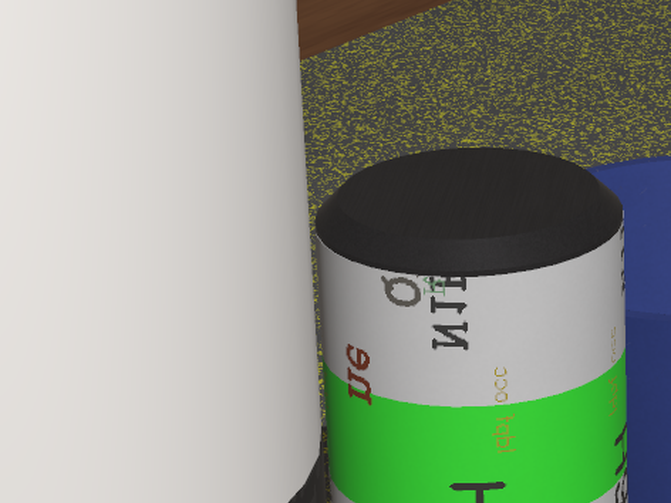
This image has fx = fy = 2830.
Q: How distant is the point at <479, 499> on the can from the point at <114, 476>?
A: 17.7 cm
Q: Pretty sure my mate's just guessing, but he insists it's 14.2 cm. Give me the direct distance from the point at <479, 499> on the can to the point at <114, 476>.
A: 17.7 cm
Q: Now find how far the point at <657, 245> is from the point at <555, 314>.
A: 13.2 cm
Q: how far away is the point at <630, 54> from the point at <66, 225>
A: 70.6 cm
